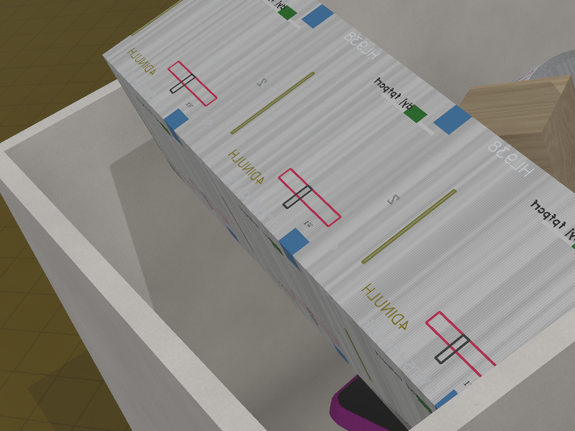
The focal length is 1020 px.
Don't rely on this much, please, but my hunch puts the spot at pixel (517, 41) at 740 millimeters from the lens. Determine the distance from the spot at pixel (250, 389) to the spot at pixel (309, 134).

~254 millimeters

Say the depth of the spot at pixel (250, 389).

~555 millimeters

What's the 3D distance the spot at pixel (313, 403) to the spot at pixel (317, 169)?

~268 millimeters

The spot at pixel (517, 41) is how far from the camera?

~561 millimeters

